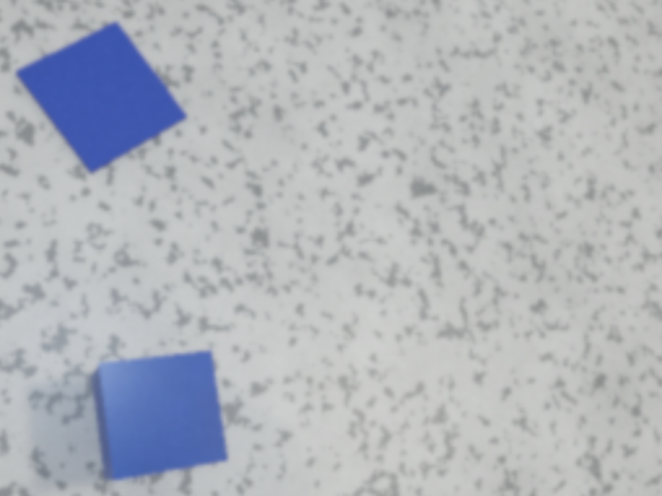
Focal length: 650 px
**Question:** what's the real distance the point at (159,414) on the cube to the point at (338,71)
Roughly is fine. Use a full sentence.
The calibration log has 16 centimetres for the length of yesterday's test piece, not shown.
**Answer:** Measured in 3D, the distance from the point at (159,414) on the cube to the point at (338,71) is 25 centimetres.

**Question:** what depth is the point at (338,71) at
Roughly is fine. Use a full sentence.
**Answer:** The z-distance from the camera to the point at (338,71) is 43 centimetres.

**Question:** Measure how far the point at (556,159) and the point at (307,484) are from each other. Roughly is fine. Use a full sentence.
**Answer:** The point at (556,159) and the point at (307,484) are 29 centimetres apart.

